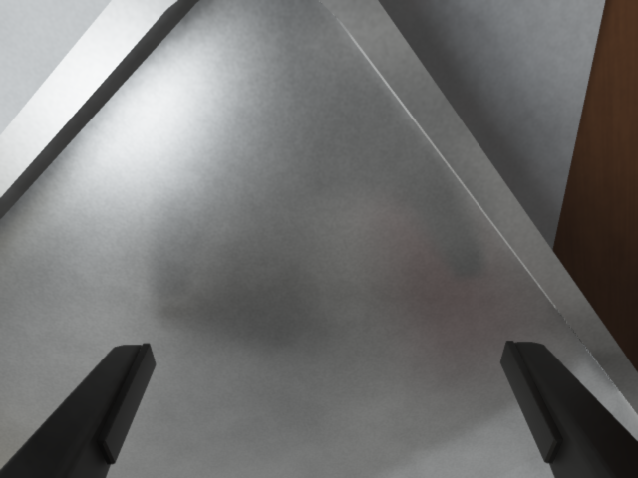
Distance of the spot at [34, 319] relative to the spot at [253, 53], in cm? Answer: around 8.7 centimeters
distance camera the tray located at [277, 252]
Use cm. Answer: around 10.5 centimeters
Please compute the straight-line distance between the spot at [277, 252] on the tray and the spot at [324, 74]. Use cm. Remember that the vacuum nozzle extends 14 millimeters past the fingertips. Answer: around 4.2 centimeters
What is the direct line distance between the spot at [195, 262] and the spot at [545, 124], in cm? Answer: around 8.5 centimeters
